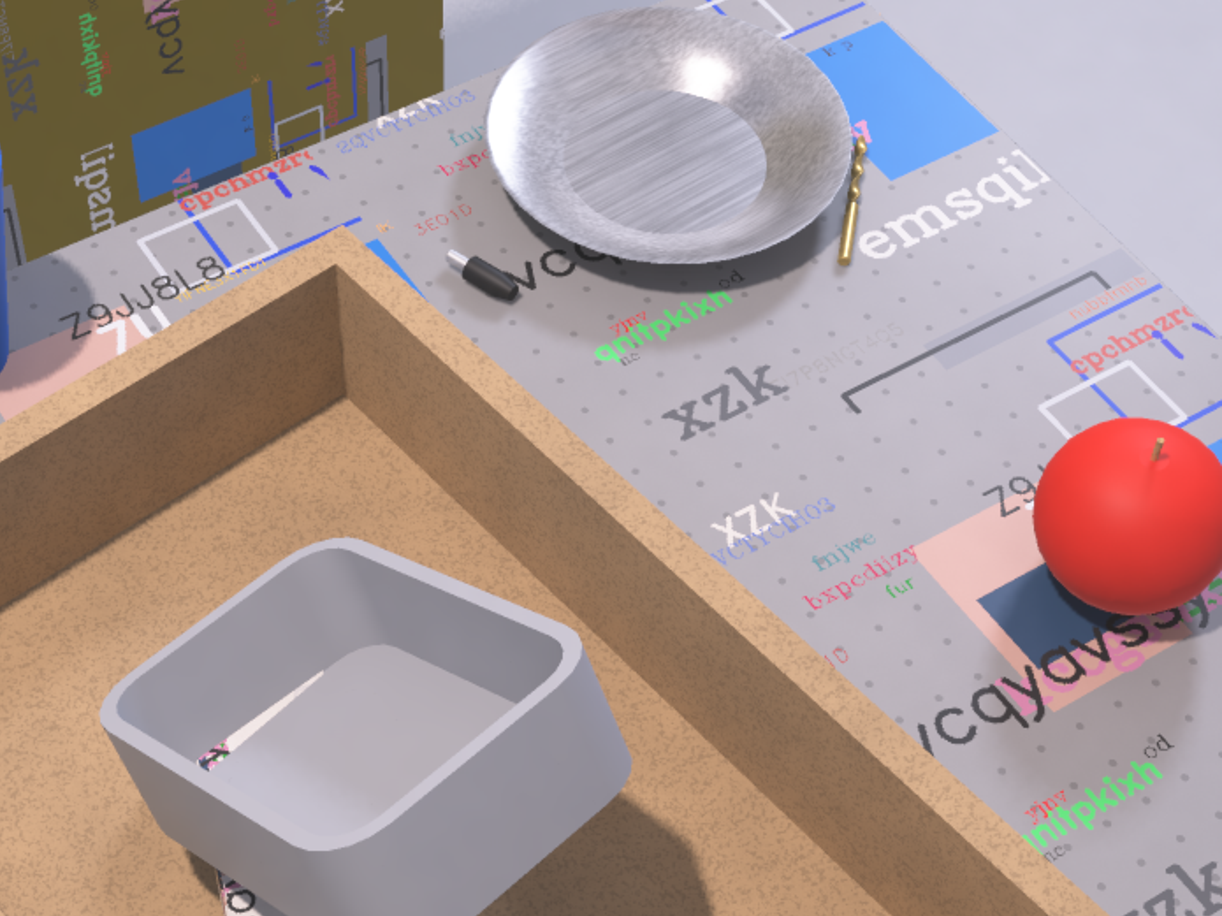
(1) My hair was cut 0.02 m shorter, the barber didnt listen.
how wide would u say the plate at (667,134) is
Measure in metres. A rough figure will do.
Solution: I'd say 0.15 m.
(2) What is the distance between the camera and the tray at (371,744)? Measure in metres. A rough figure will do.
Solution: Its depth is about 0.77 m.
